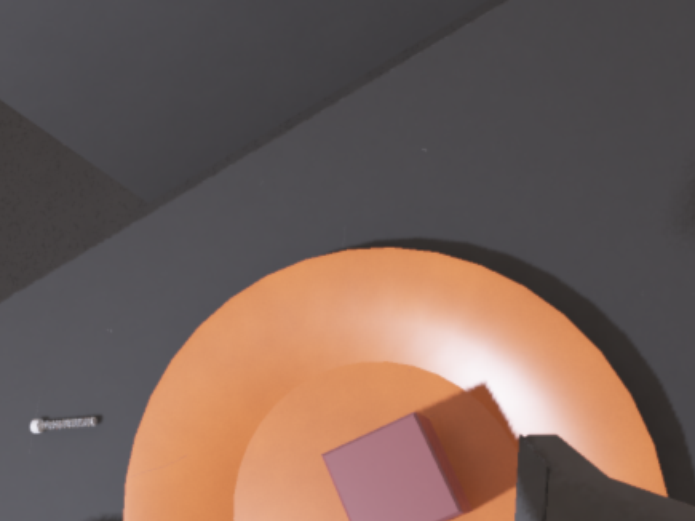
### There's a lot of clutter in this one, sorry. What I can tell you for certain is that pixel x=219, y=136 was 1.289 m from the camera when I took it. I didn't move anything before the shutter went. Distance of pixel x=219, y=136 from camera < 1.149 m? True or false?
false

